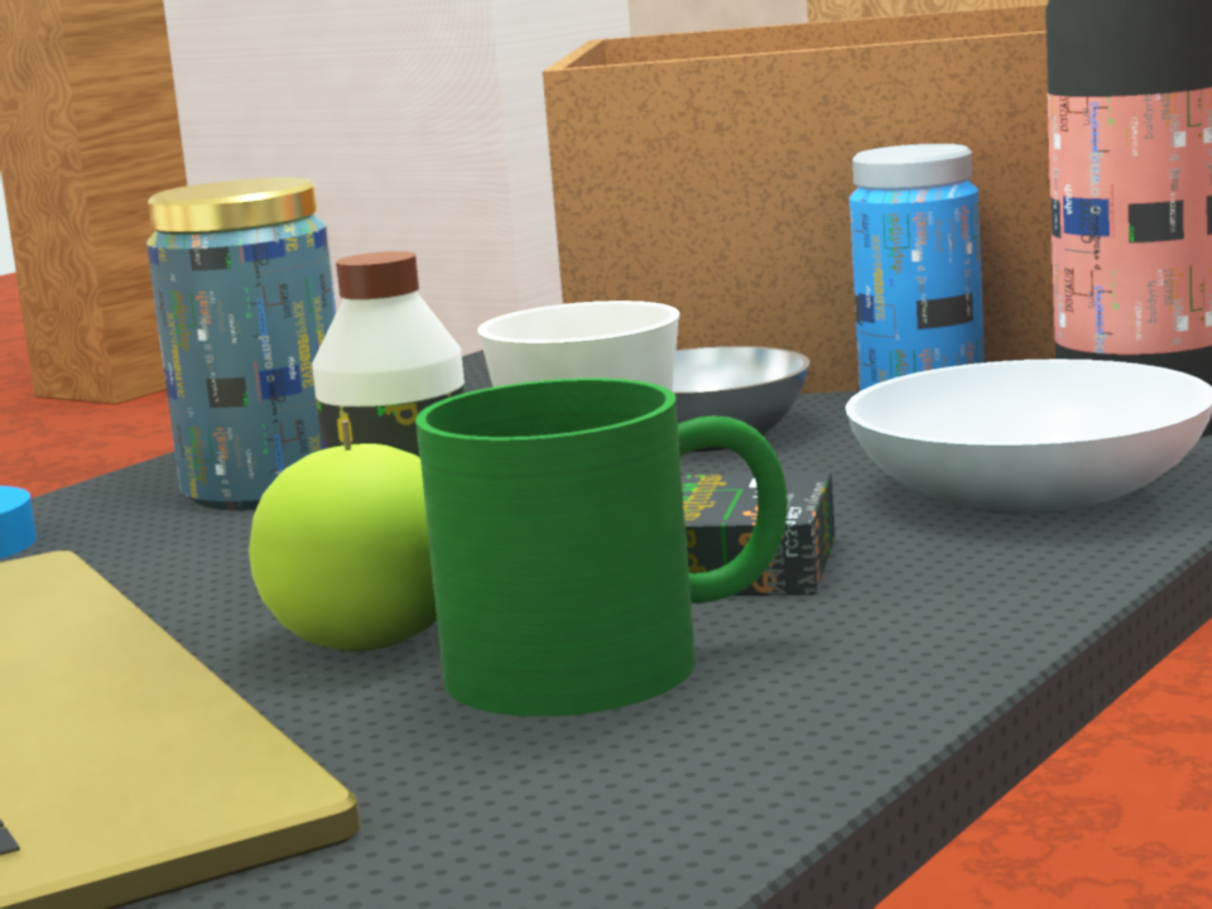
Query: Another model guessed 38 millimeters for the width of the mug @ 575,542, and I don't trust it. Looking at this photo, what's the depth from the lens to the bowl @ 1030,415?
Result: Somewhere near 904 millimeters.
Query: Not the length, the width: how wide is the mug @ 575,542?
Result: Roughly 119 millimeters.
